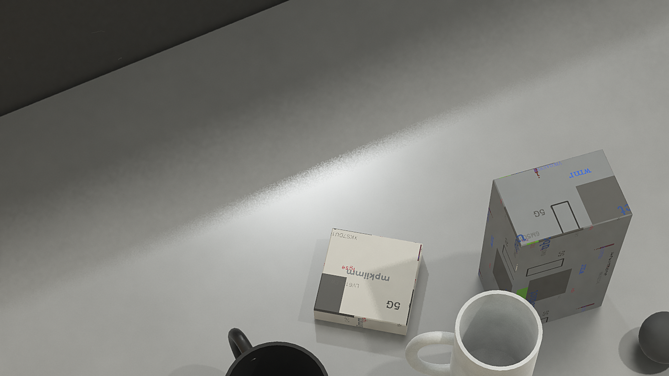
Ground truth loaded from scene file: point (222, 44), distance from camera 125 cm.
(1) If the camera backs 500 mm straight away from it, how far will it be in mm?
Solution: 1750 mm
